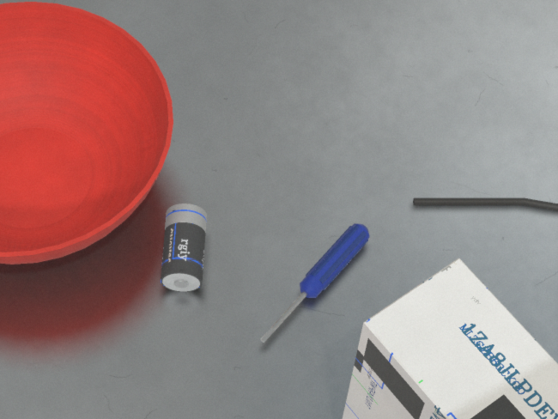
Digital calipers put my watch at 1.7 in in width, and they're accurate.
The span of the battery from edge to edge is 1 in.
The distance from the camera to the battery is 30.6 in.
